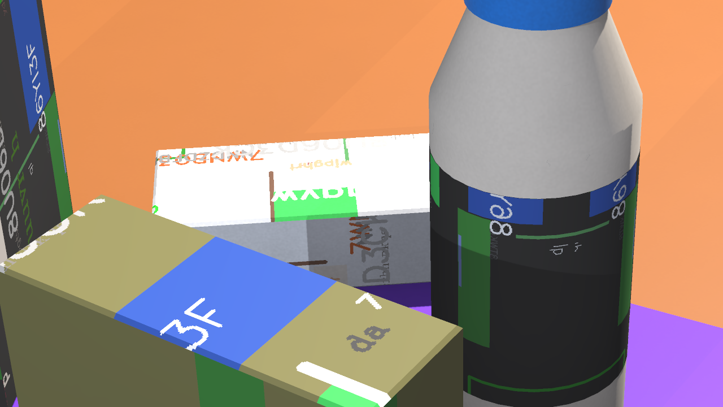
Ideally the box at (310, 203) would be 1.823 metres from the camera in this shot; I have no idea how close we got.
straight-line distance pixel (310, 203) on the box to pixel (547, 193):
0.102 metres
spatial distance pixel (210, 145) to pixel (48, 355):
0.186 metres
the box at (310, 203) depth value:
0.433 metres
